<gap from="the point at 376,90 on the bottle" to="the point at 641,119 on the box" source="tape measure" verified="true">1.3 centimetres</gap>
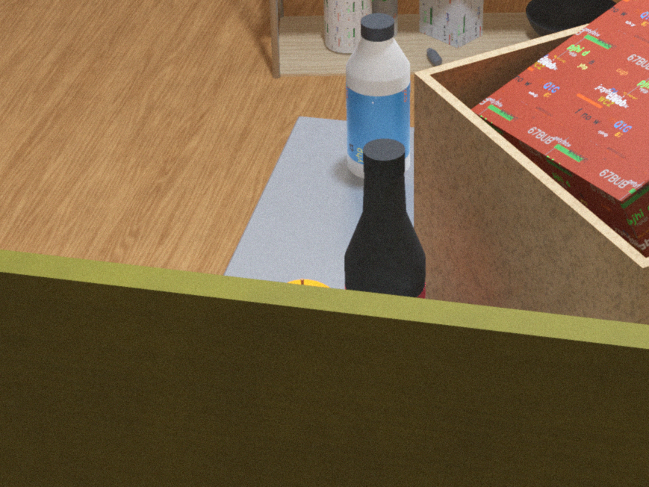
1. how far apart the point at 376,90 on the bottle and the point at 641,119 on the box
Roughly 38 centimetres. The 1.3 centimetres figure must have the wrong number or unit.
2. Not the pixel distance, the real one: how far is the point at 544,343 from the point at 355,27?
247 centimetres
